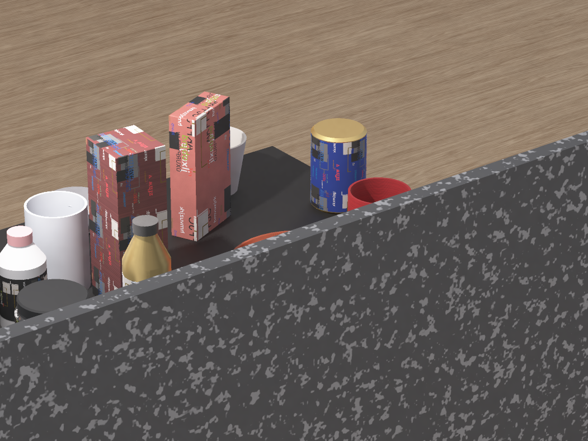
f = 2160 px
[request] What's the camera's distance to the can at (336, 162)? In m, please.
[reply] 2.8 m
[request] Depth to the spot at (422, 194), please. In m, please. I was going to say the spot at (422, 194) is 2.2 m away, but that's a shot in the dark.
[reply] 2 m
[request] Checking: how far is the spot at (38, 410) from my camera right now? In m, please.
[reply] 1.8 m
